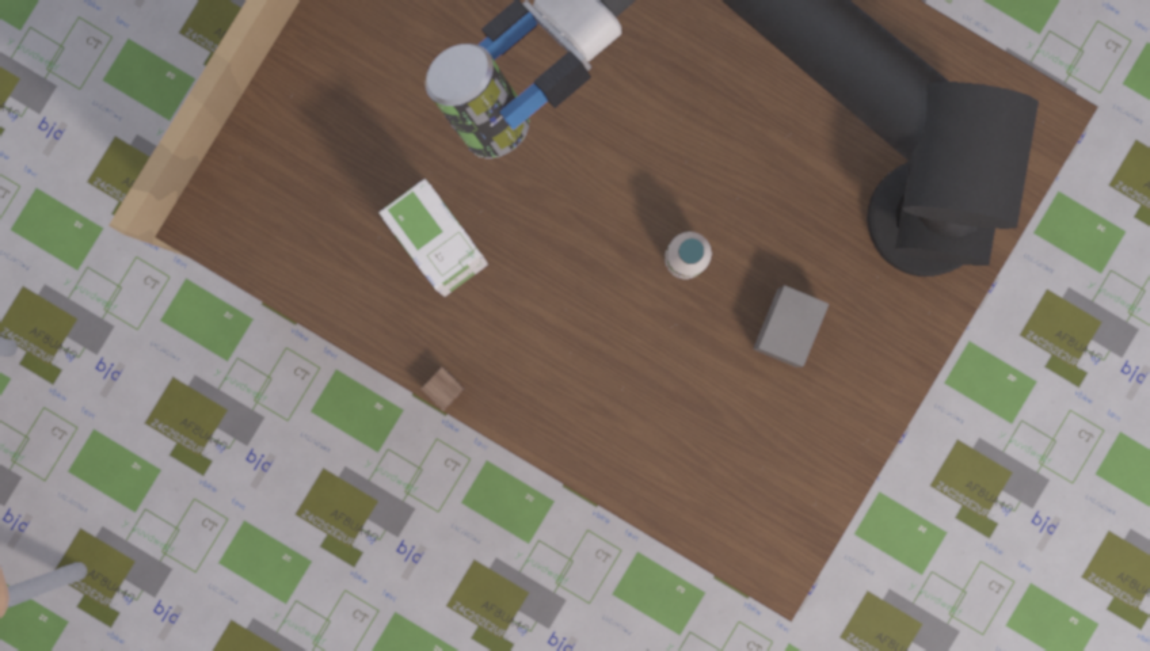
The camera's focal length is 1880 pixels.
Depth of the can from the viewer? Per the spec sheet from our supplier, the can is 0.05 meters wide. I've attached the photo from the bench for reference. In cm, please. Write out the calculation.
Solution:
Physical size ≈ 5.0 cm (as stated)
Edges: (449, 122), (506, 79)
Size in the image = √((506 - 449)² + (122 - 79)²) = 71 px
Depth = focal length × physical size / size in the image = 1880 × 5.0 / 71 = 132.4 cm
